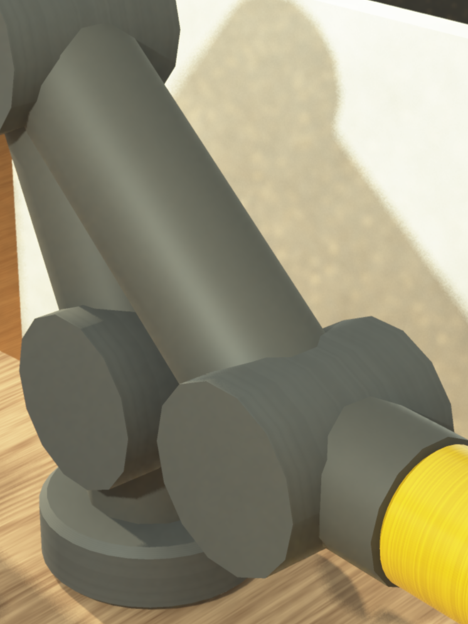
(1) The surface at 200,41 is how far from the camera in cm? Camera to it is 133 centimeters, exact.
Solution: 133
